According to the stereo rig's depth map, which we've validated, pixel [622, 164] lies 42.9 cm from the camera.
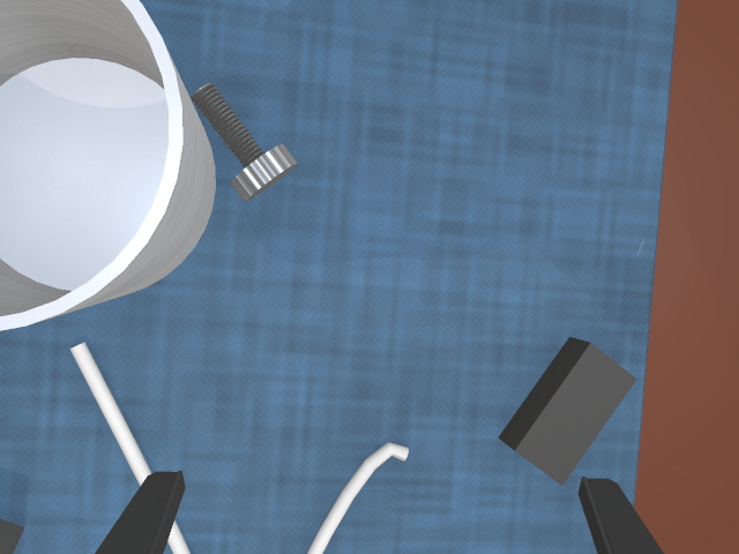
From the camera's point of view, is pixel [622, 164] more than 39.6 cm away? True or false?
true

